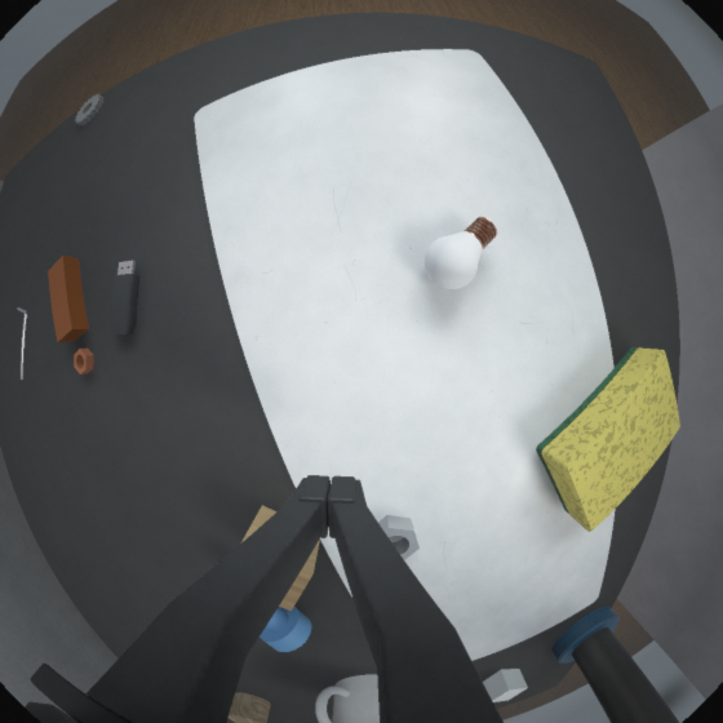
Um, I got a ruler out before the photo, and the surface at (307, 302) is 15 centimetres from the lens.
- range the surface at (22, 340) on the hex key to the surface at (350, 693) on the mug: 46 centimetres
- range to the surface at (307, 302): 15 centimetres
